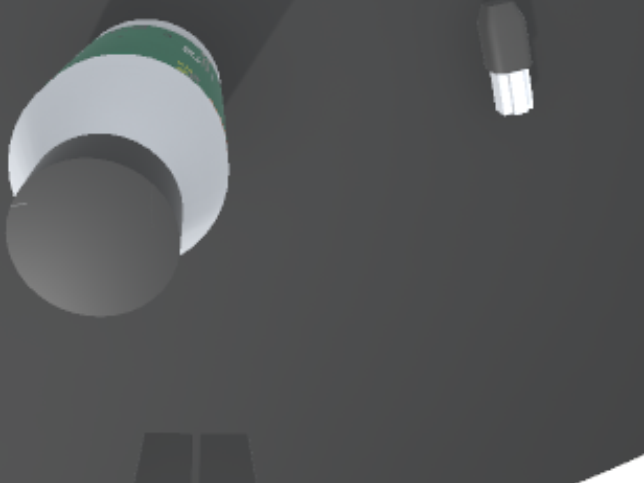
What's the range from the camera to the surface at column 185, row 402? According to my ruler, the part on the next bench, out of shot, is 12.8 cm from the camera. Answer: Approximately 25.1 cm.
